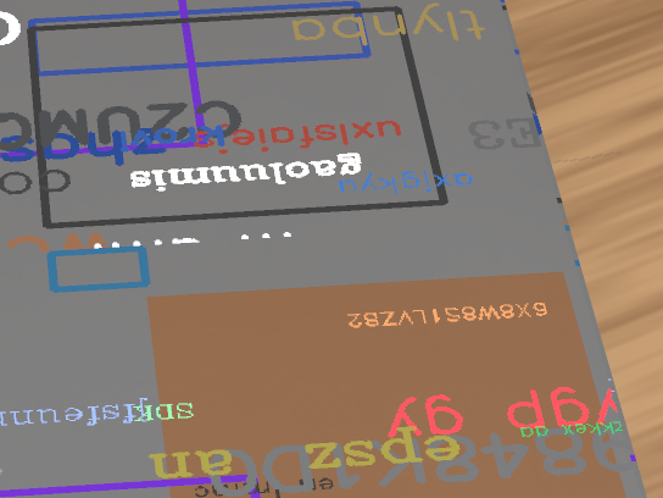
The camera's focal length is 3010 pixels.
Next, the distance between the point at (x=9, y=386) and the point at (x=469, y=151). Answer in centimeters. 8.6 centimeters
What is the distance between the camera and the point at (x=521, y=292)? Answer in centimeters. 44.3 centimeters
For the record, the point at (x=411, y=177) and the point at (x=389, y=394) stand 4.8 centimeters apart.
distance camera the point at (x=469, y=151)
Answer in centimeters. 46.9 centimeters
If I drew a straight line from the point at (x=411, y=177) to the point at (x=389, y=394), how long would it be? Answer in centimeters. 4.8 centimeters
